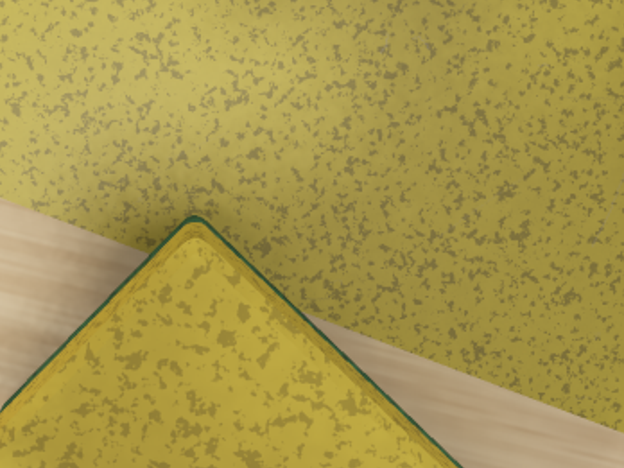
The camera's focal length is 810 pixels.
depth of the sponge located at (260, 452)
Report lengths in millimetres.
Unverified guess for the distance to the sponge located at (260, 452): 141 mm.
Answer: 132 mm
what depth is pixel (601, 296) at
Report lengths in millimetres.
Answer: 164 mm
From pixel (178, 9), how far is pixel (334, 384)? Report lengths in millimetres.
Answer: 70 mm
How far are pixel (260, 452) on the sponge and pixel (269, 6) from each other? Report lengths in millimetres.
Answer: 77 mm
